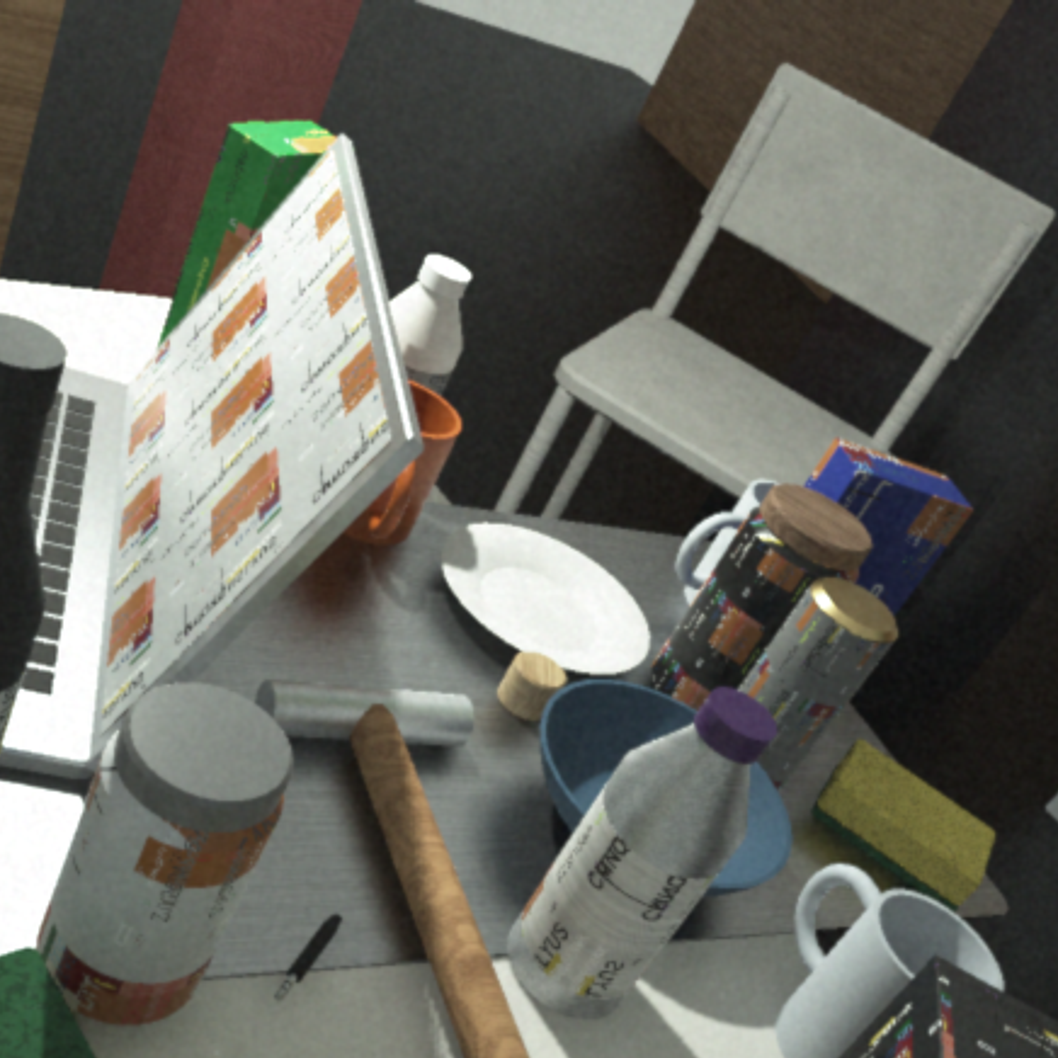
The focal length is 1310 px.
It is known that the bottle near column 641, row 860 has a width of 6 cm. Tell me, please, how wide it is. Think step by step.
Physical size = 6.0 cm, as given
No estimate is needed, so the answer is 6.0 cm.
